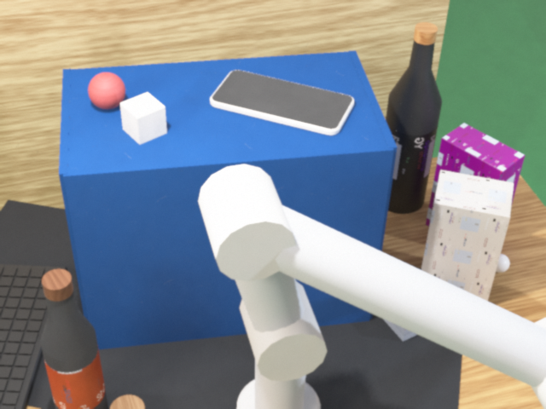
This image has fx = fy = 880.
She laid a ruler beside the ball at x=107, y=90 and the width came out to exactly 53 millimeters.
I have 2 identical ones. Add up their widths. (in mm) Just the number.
106
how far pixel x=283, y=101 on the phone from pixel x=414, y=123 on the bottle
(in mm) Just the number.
341
